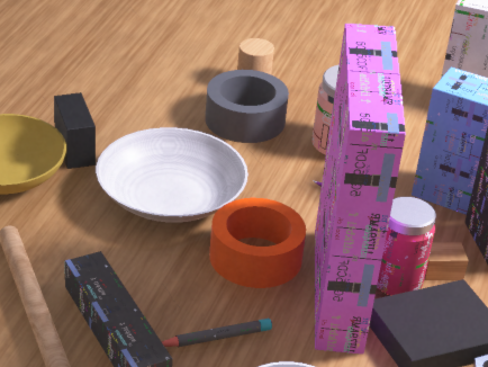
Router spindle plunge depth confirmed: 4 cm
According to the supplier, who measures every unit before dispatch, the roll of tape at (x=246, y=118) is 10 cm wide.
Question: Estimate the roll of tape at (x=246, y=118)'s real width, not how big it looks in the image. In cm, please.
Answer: 10 cm.

